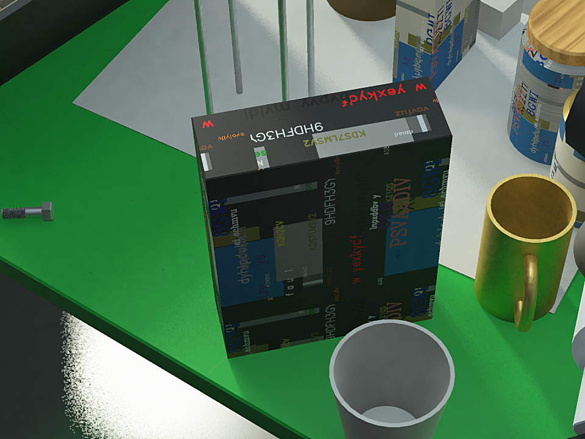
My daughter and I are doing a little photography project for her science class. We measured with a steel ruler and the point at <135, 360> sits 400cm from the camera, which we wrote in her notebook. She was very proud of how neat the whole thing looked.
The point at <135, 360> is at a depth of 400cm.
